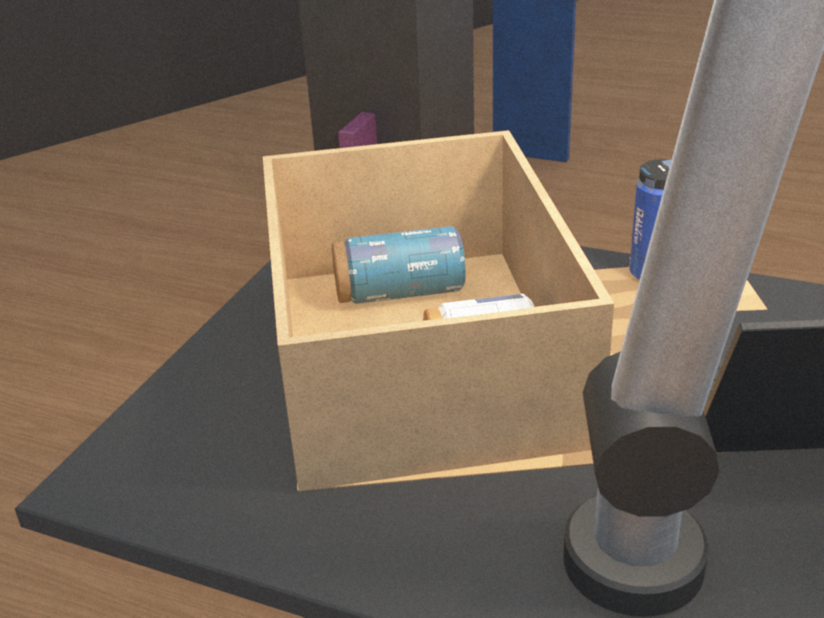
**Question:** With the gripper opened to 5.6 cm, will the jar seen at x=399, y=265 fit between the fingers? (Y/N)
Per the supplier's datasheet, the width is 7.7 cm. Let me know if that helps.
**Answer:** N

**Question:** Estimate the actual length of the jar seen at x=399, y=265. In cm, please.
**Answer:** 15.3 cm

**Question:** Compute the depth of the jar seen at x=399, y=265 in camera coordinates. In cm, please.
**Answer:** 117.6 cm

